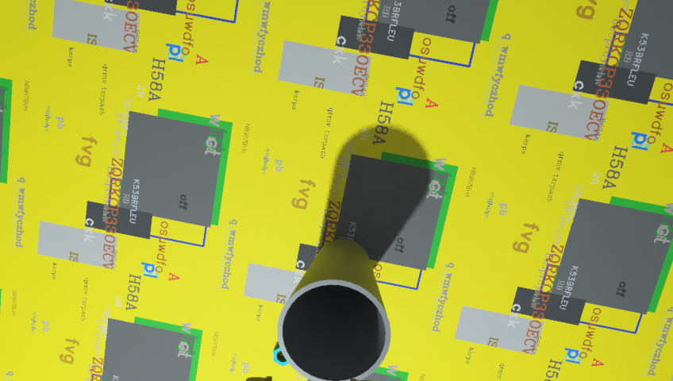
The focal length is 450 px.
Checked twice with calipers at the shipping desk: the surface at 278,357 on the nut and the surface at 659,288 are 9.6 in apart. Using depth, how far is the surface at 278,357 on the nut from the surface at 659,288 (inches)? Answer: 9.6 in, as you mentioned.
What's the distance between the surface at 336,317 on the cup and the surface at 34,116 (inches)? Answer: 8.9 in
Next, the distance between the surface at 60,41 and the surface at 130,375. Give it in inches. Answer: I get 8.7 in.
